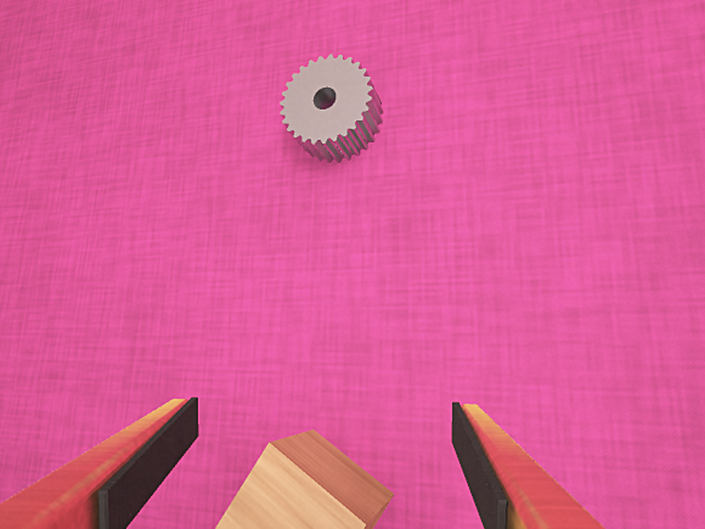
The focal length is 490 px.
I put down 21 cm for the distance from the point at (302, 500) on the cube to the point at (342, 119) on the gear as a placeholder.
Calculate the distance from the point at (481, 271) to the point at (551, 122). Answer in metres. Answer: 0.078
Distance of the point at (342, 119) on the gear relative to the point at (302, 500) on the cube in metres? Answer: 0.166
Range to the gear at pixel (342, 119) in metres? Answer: 0.234
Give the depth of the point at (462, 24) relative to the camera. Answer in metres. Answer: 0.252
